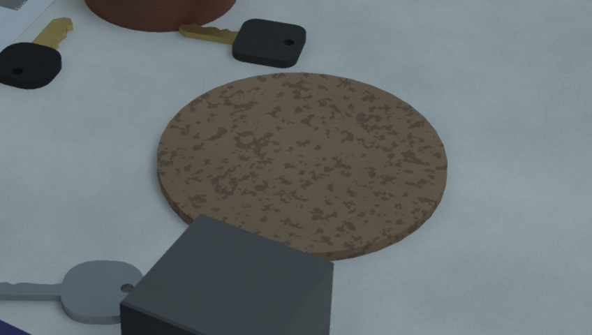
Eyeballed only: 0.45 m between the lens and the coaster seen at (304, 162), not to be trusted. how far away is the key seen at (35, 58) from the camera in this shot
0.565 m

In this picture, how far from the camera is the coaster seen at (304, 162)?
0.522 m

